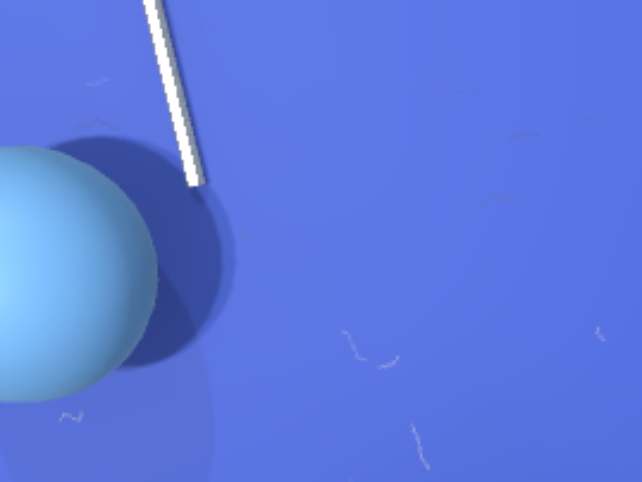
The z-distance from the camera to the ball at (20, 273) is 15.4 cm.
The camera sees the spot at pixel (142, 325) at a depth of 17.1 cm.
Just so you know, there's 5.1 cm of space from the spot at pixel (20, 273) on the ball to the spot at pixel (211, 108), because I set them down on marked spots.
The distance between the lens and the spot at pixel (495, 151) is 19.2 cm.
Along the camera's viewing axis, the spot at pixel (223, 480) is 20.9 cm out.
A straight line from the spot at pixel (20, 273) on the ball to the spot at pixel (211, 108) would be 5.1 cm long.
